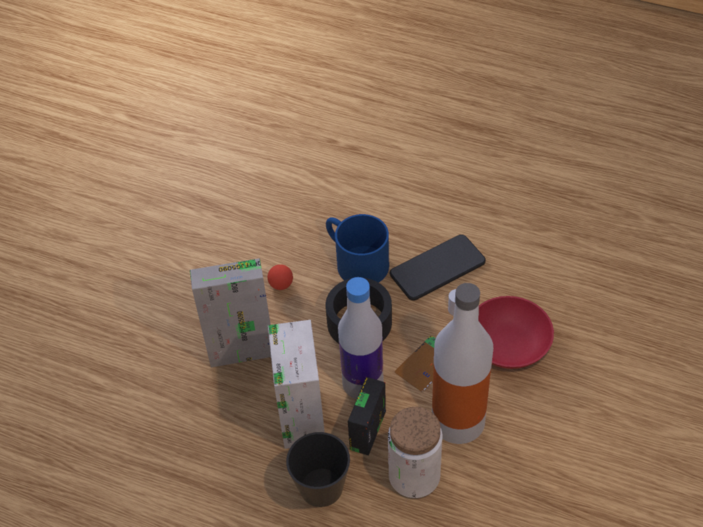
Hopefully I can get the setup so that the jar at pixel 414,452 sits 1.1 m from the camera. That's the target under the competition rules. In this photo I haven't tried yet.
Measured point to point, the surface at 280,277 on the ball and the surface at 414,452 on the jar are 0.42 m apart.
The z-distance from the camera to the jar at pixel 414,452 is 1.42 m.
